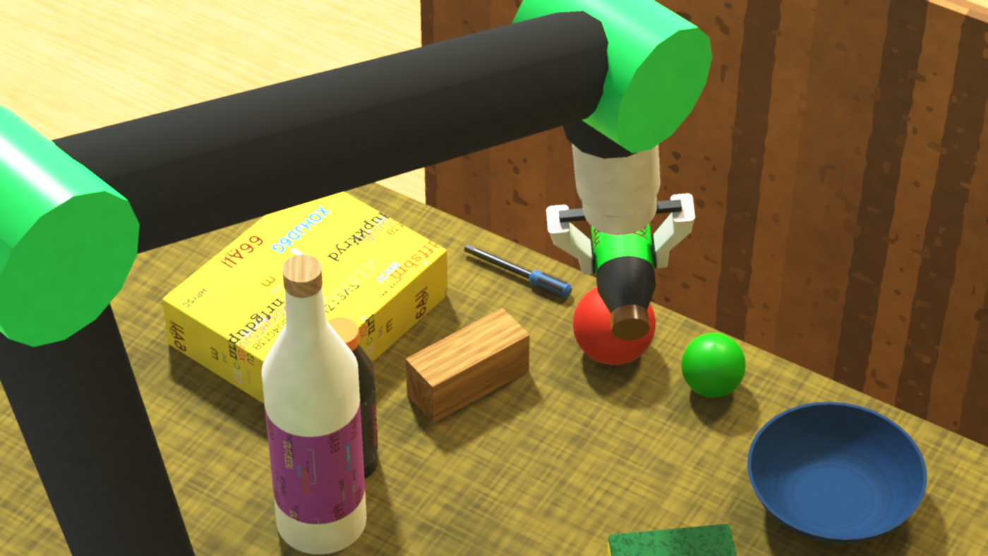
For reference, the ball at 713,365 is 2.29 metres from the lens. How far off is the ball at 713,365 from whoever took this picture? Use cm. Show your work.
Depth ≈ 229.0 cm (from the question)
There's nothing to calculate: the depth is 229.0 cm.
